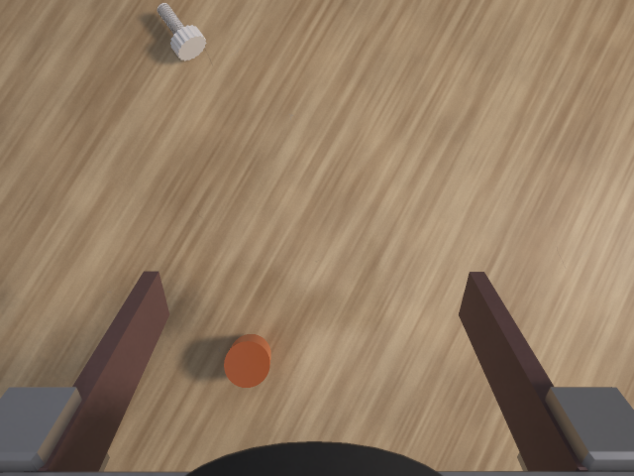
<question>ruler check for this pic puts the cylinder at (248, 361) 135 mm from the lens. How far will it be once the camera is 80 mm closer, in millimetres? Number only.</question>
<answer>55</answer>
